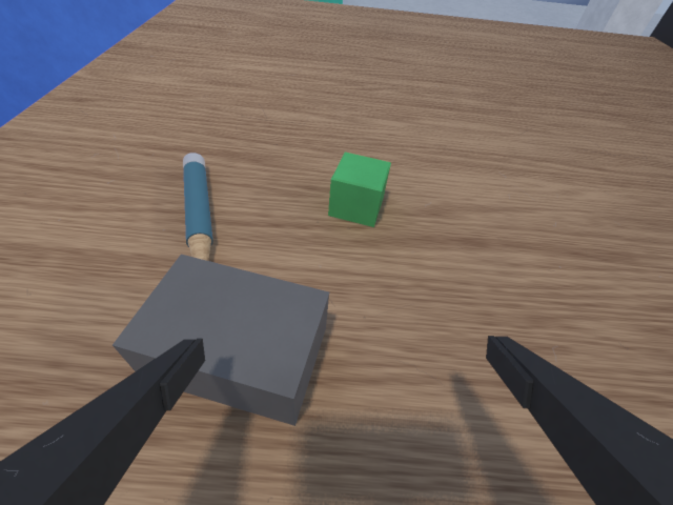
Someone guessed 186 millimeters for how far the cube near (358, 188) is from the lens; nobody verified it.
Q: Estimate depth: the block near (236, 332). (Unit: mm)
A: Close to 147 millimeters.
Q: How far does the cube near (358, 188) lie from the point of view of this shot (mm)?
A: Maybe 225 millimeters.
